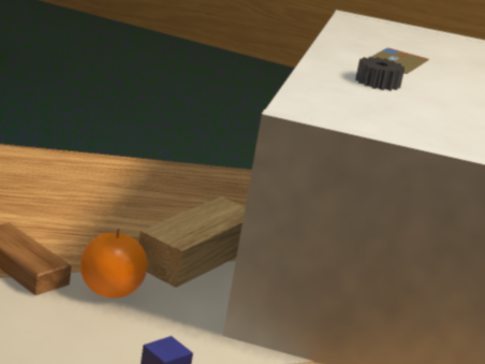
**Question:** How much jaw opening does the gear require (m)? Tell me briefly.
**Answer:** In reality, the gear is 0.049 metres wide.

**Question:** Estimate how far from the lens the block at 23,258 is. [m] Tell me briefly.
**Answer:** Relative to the camera, the block at 23,258 sits at a depth of 1.159 metres.

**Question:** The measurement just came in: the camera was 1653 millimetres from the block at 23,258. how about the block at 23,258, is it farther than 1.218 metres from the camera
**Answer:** Yes

